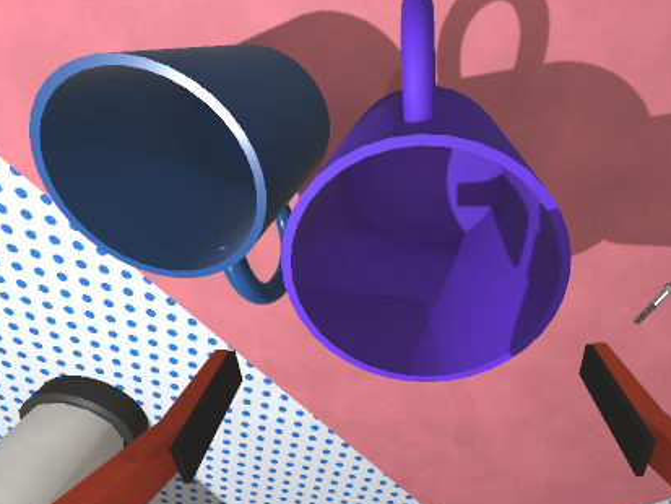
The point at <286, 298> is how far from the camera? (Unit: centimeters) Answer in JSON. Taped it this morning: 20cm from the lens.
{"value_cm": 20}
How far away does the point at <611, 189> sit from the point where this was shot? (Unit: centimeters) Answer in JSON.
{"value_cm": 14.1}
